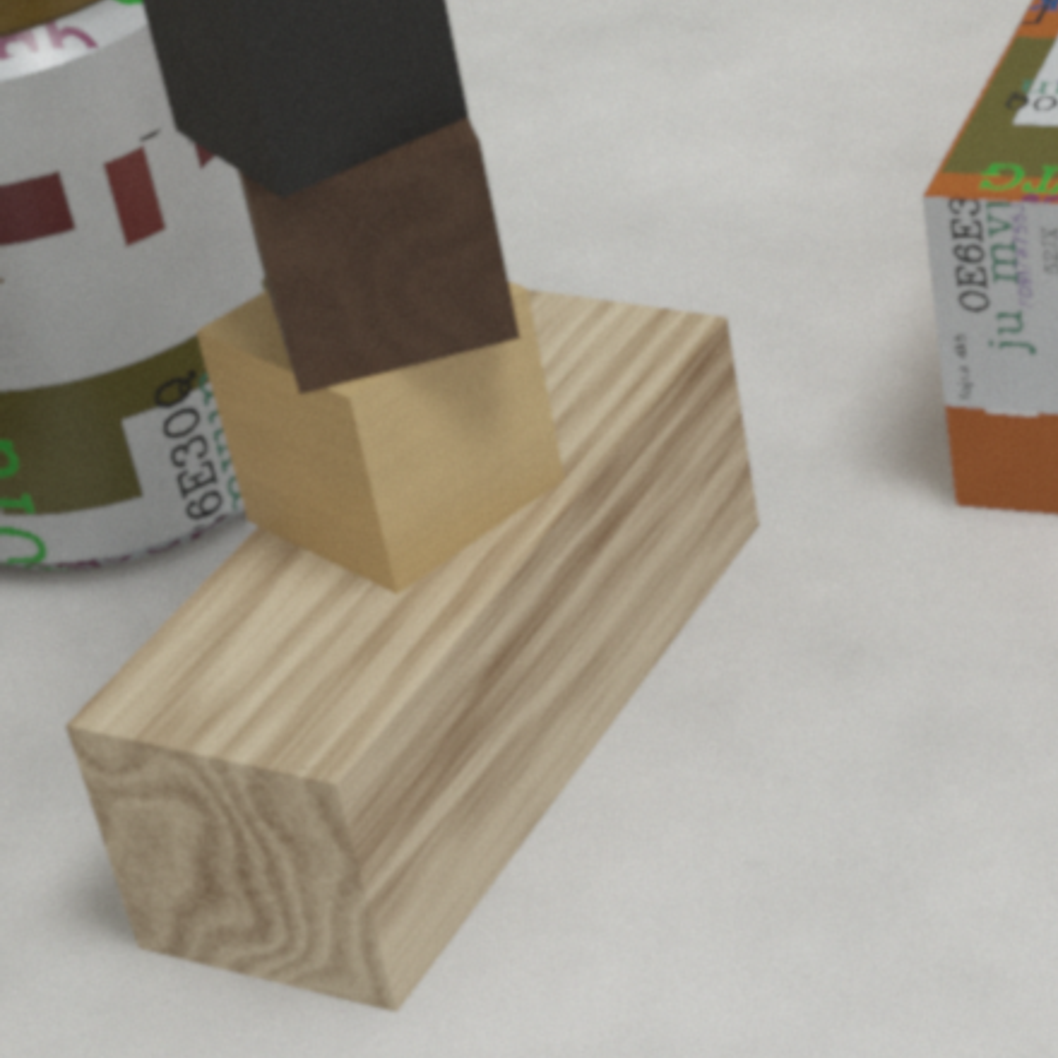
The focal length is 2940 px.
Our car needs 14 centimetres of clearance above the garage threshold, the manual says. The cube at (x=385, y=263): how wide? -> 3.4 centimetres
